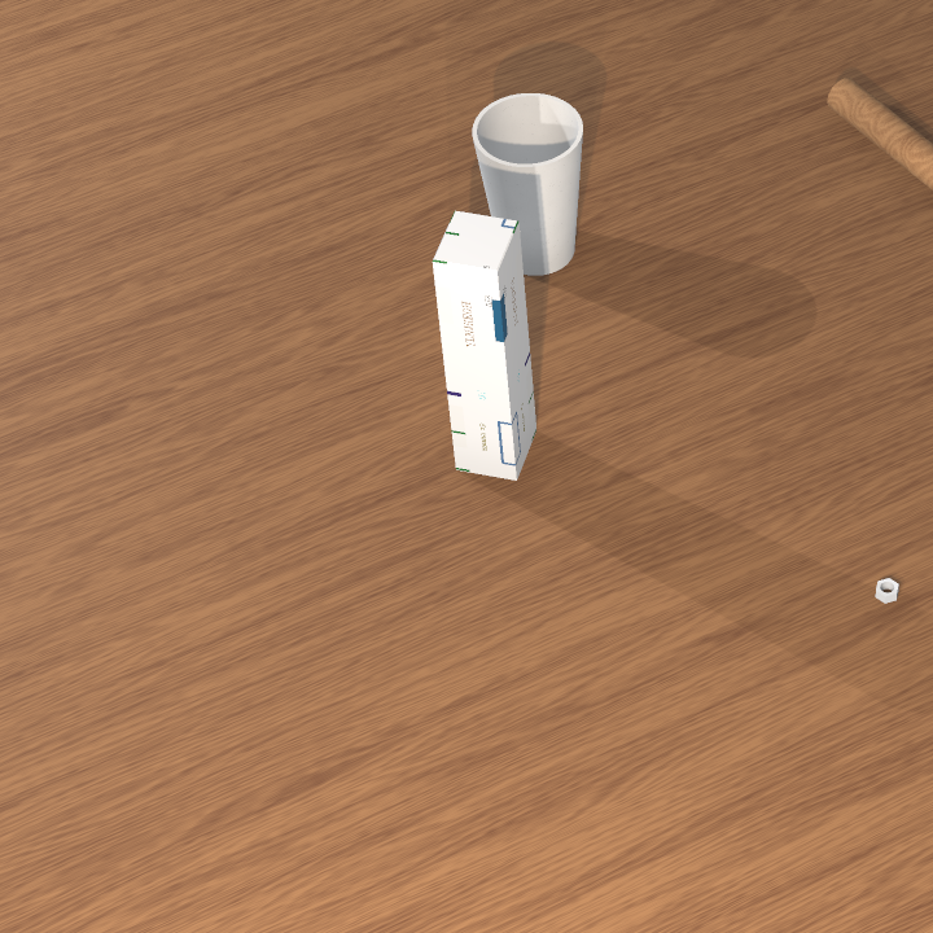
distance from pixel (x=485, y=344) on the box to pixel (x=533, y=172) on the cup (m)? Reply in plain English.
I'd say 0.17 m.
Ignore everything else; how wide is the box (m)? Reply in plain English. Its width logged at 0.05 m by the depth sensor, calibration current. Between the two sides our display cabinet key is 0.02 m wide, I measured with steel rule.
0.05 m
